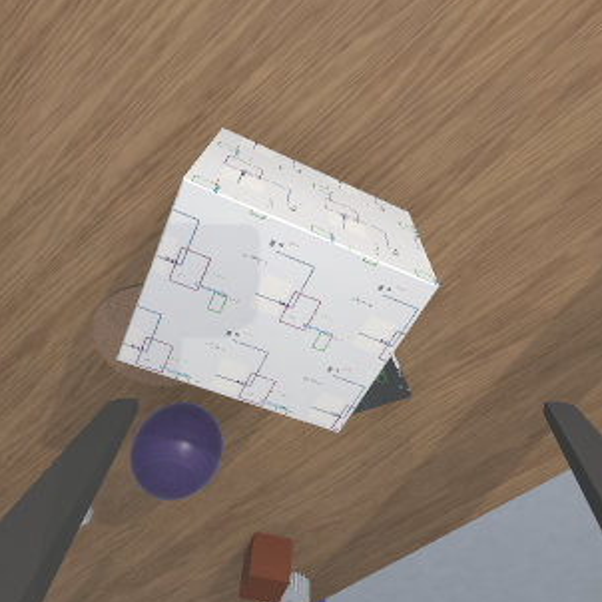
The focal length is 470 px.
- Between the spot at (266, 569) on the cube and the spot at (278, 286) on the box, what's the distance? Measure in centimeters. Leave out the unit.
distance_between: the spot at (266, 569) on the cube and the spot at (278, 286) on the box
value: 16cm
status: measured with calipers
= 16
